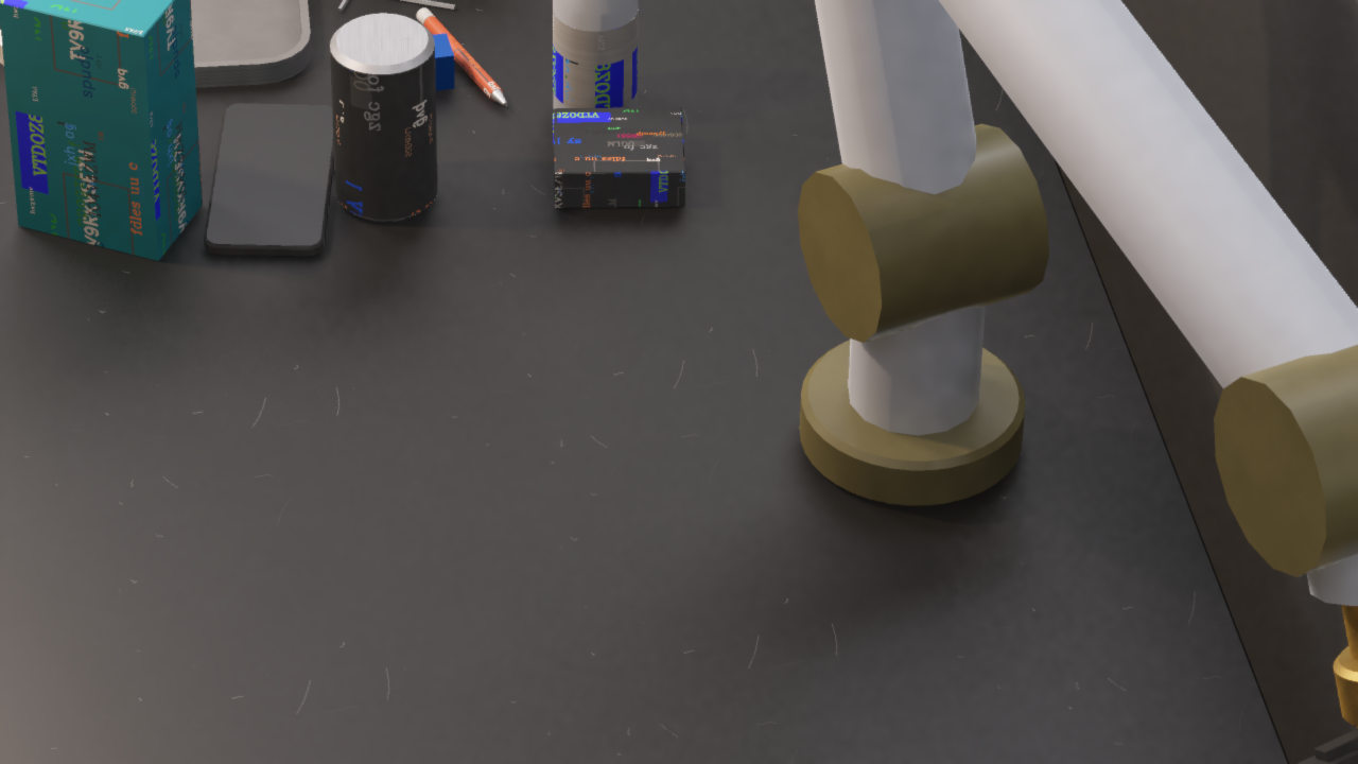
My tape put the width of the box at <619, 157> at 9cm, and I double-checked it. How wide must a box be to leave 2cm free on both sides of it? 13cm.
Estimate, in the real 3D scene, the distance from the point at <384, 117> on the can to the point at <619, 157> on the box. ~18cm.
